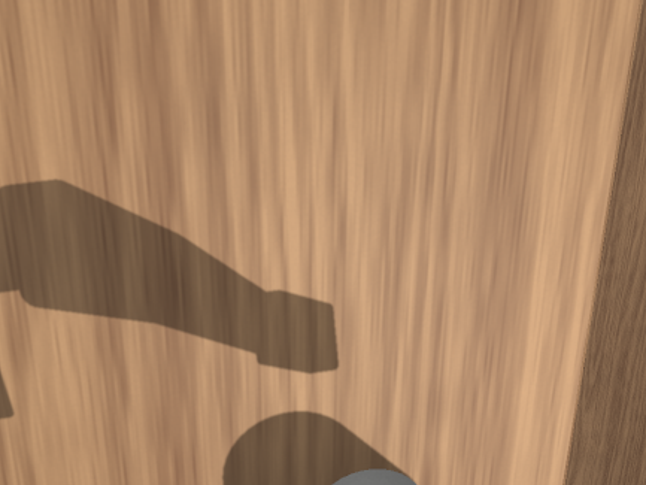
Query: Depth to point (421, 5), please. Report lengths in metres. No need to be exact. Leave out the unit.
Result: 0.13
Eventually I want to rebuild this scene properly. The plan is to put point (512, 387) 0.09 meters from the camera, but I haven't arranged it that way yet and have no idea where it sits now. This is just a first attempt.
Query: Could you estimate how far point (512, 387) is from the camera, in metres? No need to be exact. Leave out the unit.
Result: 0.16
